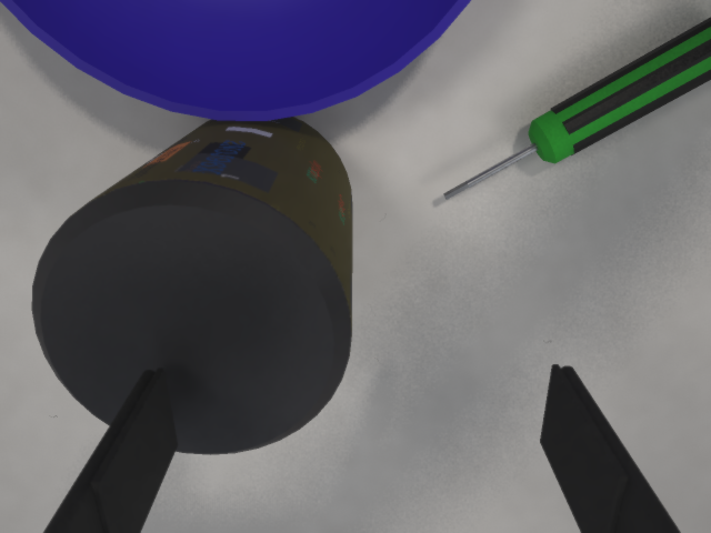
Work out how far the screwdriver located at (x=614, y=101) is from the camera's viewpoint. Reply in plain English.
I'd say 18.9 cm.
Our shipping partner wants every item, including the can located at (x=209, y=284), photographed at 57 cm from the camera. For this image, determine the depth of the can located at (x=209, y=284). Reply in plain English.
Around 11.7 cm.
